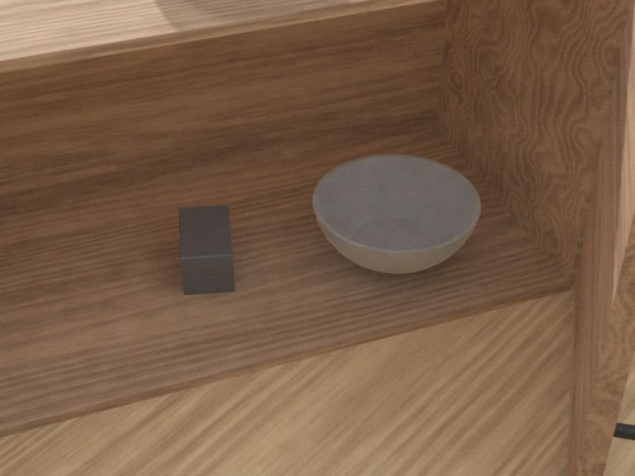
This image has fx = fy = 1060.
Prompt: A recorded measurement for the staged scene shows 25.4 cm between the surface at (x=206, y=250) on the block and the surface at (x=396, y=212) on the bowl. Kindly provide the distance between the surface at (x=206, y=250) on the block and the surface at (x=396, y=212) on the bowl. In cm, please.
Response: 25.4

